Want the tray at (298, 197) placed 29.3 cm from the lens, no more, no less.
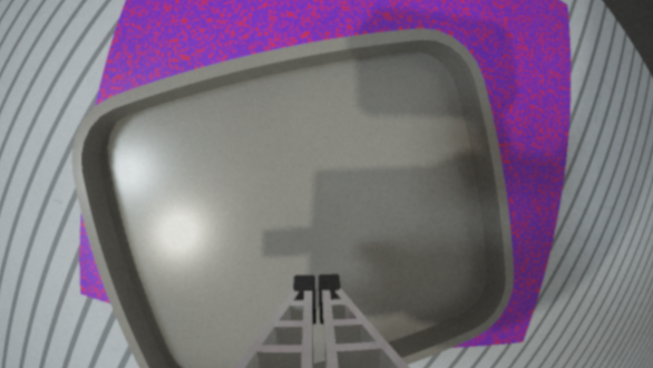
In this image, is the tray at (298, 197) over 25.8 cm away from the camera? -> No
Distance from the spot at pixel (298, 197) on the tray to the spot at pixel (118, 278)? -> 9.5 cm
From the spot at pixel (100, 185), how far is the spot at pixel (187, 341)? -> 8.9 cm
